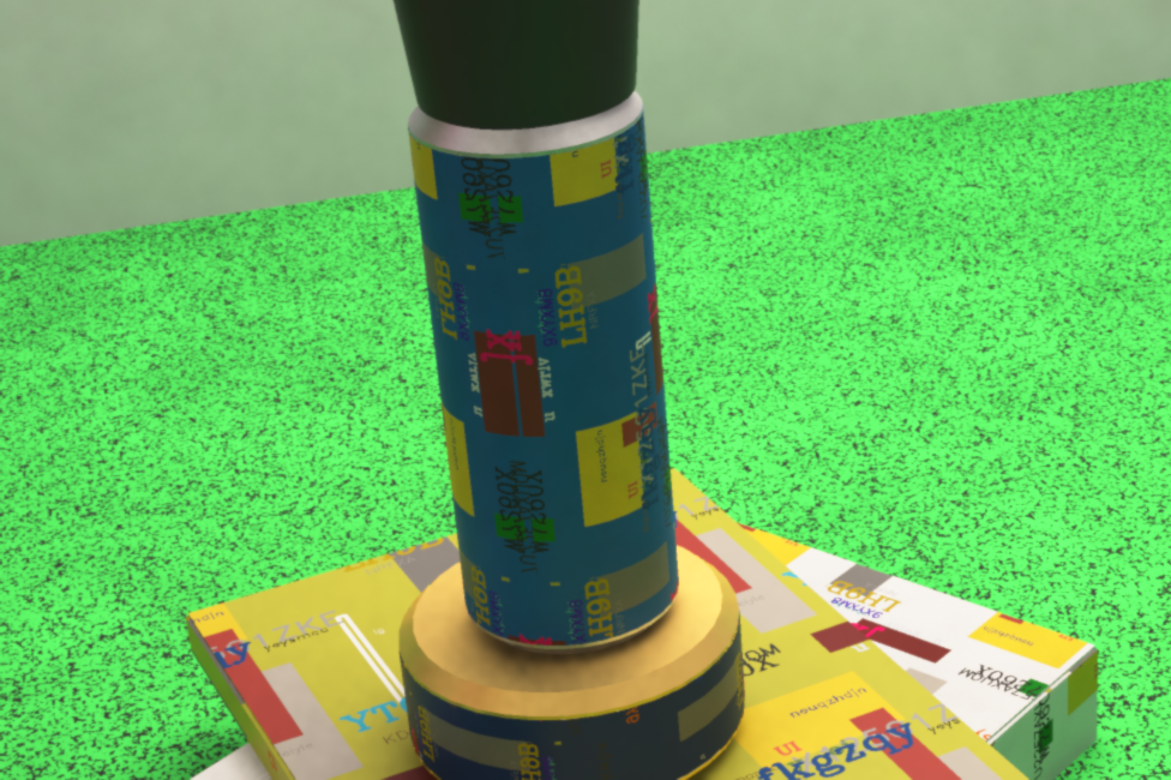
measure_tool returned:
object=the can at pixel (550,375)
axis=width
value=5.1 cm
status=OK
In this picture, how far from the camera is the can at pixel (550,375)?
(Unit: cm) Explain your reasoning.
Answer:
Physical size: about 5.1 cm (from the question)
Edge pixels: (439, 384), (661, 367)
Size in pixels = sqrt((661 - 439)^2 + (384 - 367)^2) = 223 px
Focal length: about 2410 px
Distance = focal length * physical size / size in pixels = 2410 * 5.1 / 223 = 55.1 cm
